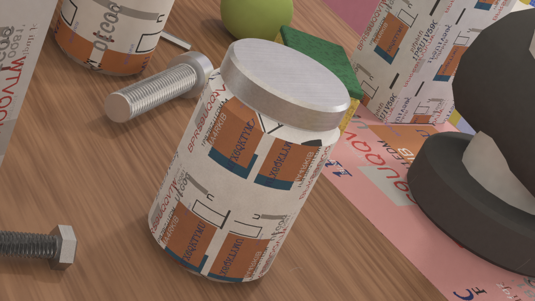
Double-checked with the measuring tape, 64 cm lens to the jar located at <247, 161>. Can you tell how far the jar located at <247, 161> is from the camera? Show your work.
Depth = 64.0 cm (your figure)
Answer: 64.0 cm
